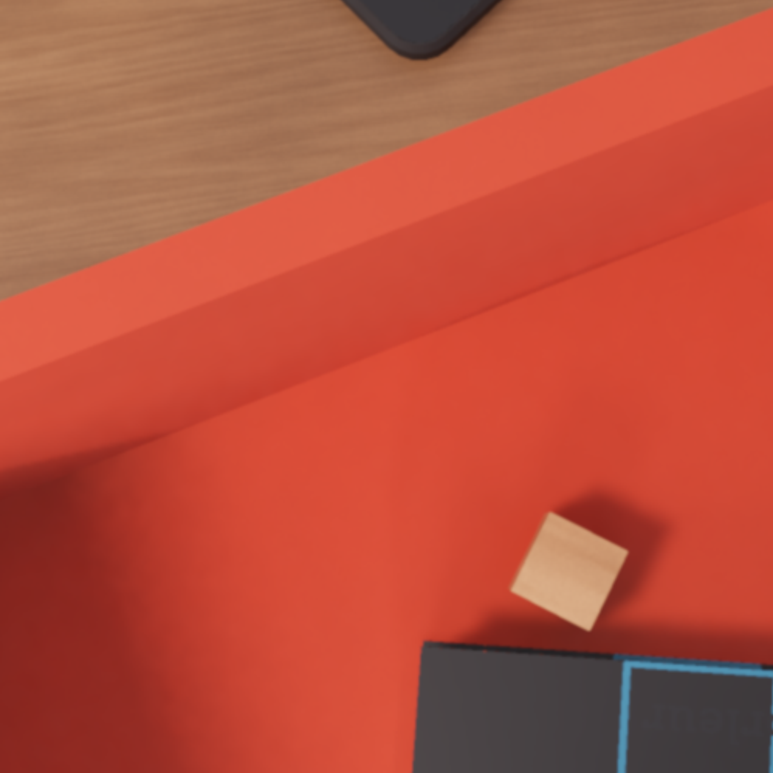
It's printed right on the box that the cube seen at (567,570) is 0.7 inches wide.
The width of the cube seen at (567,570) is 0.7 inches.
